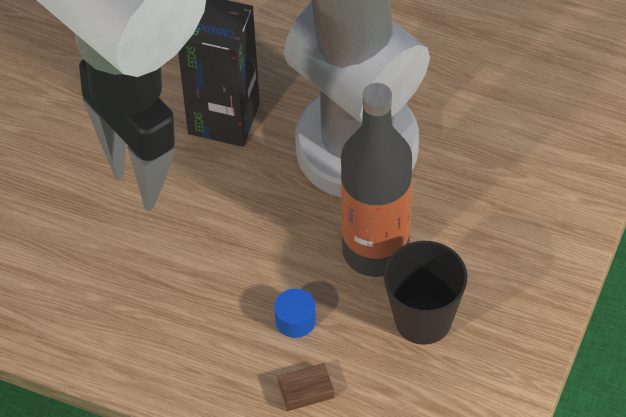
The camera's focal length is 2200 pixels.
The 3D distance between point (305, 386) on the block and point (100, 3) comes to 0.6 m.
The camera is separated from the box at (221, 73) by 2.5 m.
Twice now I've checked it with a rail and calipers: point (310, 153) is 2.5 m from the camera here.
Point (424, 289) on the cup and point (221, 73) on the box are 0.3 m apart.
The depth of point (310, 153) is 2.5 m.
